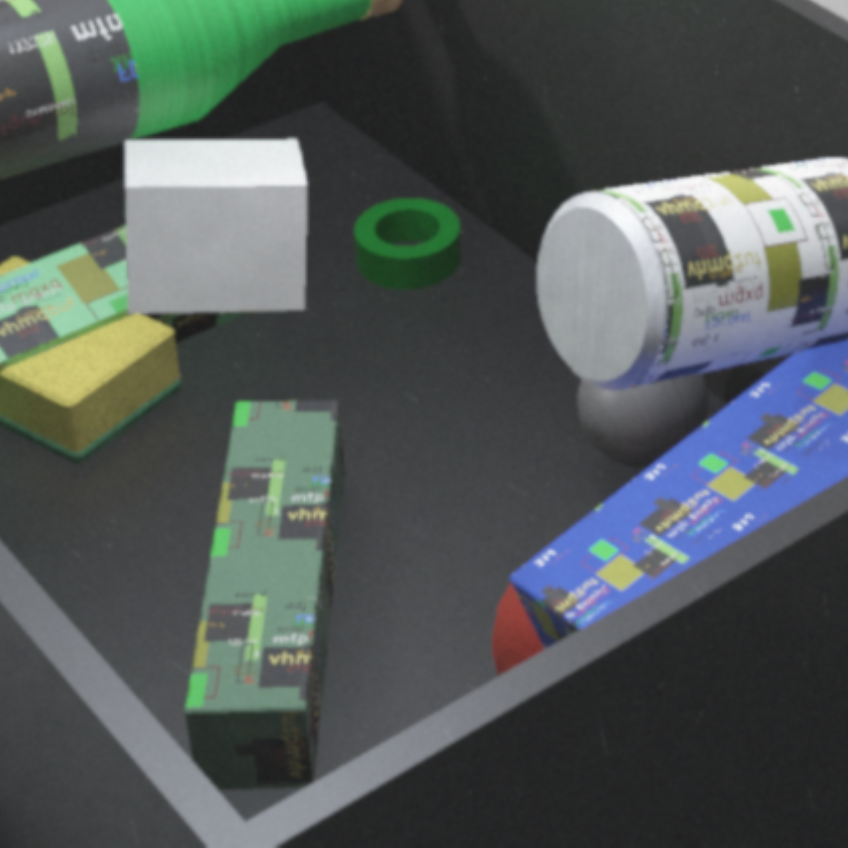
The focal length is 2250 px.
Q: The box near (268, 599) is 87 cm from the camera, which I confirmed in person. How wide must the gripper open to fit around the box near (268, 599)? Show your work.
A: Depth ≈ 87.0 cm (given)
Endpoints: (206, 587), (332, 600)
Size in pixels = √((332 - 206)² + (600 - 587)²) = 127 px
Physical size = depth · size in pixels / focal length = 87.0 · 127 / 2250 = 4.9 cm
